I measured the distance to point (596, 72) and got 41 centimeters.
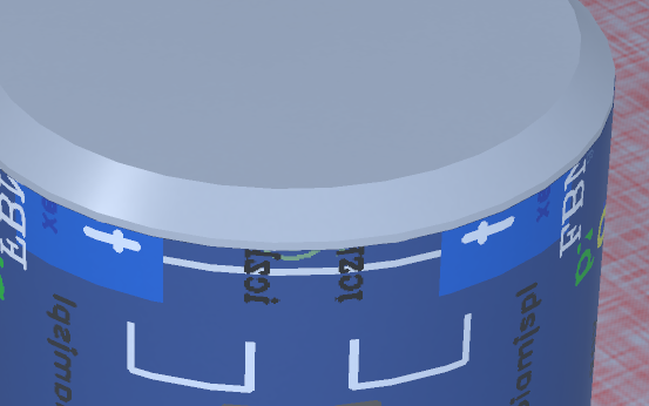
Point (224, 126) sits 39 centimeters from the camera.
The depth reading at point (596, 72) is 41 centimeters.
